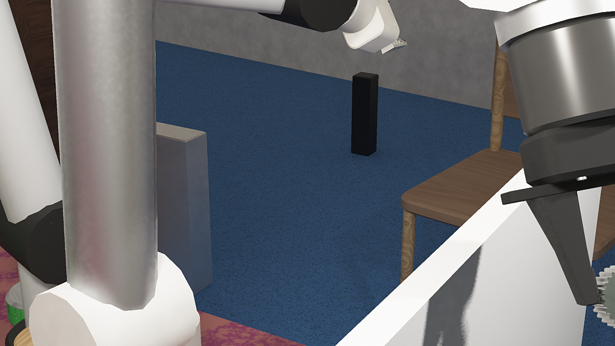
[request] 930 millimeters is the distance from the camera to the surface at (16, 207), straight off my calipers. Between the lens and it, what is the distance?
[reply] 930 millimeters
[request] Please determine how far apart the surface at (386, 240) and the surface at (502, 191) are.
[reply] around 2221 millimeters
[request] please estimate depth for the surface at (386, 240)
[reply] around 2837 millimeters
